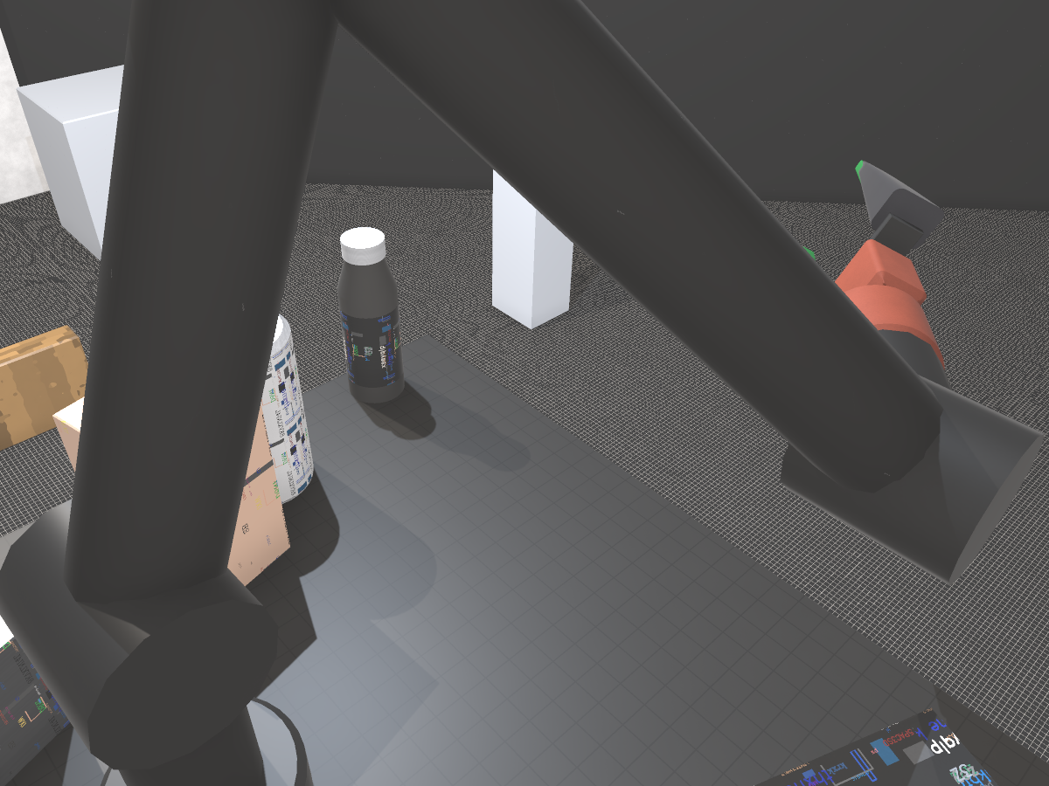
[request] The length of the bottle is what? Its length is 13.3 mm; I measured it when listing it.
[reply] About 13.3 cm, going by the photo. Is 13.3 mm a typo?
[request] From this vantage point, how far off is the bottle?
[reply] 61.8 cm
